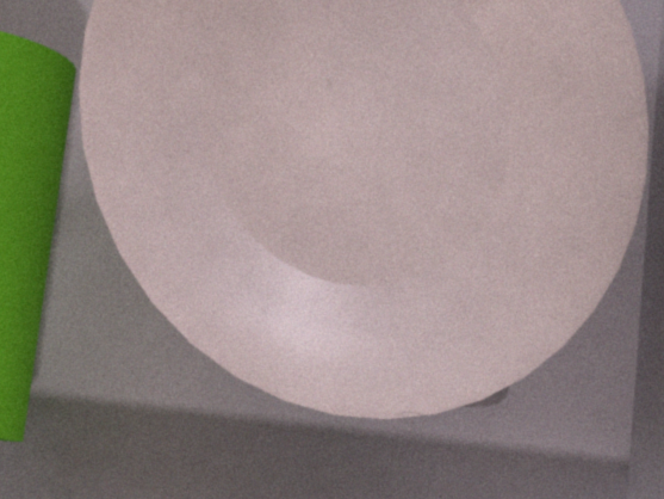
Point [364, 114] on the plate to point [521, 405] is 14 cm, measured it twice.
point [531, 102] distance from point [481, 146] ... 2 cm
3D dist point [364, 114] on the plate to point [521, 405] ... 14 cm
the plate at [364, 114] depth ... 47 cm
